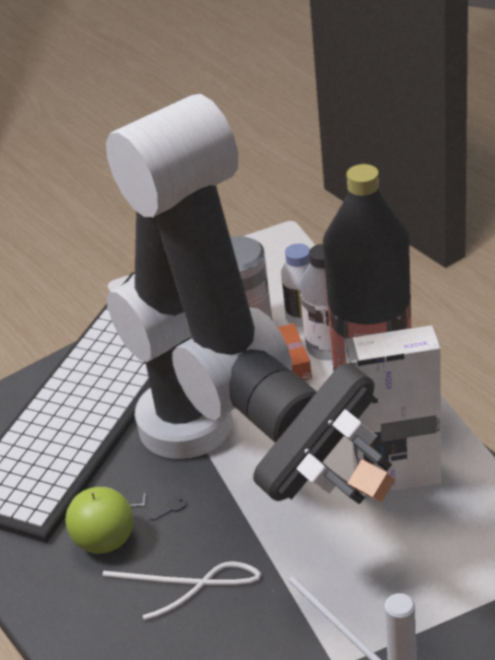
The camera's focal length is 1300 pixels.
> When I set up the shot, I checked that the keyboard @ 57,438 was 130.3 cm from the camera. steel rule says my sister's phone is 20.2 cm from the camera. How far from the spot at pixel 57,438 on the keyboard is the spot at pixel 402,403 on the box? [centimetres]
36.5 cm
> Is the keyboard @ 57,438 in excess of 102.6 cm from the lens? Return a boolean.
True
